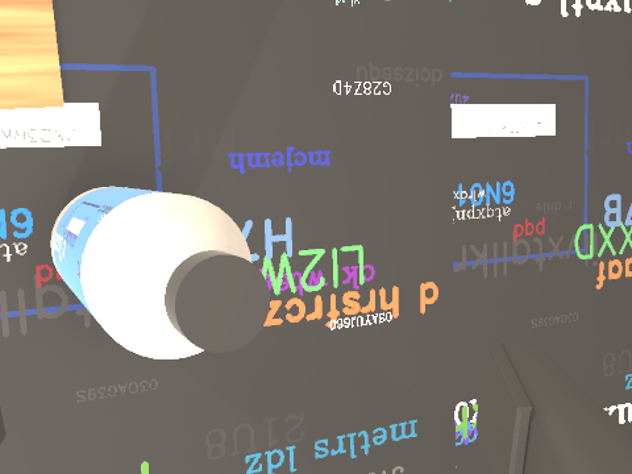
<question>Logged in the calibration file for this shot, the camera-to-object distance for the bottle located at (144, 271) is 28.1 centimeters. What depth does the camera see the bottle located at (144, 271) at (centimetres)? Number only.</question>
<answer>28.1</answer>
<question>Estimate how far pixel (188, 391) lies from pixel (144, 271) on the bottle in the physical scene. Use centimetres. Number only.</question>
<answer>23.4</answer>
